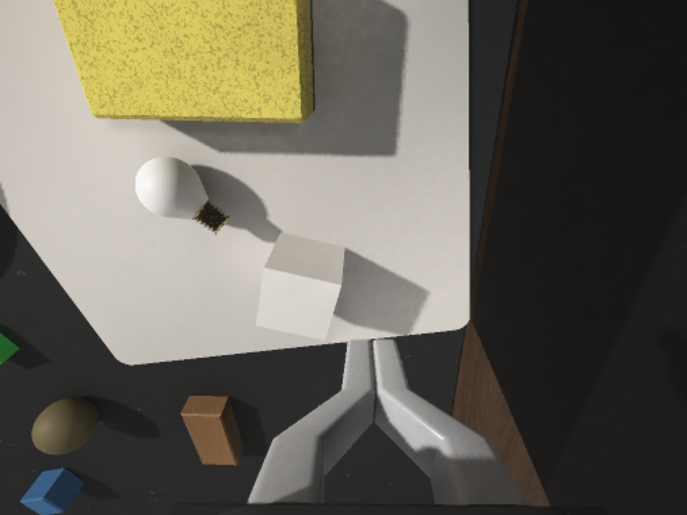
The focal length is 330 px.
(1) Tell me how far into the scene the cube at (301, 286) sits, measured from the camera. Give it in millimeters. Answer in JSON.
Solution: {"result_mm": 171}
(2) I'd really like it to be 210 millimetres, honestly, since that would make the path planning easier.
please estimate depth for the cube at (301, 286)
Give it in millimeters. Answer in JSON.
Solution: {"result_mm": 171}
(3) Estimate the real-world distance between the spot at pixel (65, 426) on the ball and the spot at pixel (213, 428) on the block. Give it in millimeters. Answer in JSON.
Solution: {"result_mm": 113}
